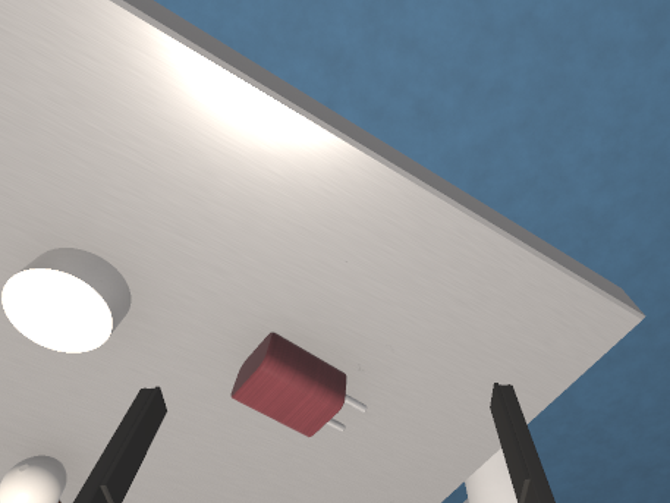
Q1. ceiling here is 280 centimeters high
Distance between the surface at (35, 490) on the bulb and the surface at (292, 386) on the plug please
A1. 16.6 centimeters.

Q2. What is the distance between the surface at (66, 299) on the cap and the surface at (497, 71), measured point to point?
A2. 92.7 centimeters.

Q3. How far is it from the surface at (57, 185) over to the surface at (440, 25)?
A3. 86.4 centimeters.

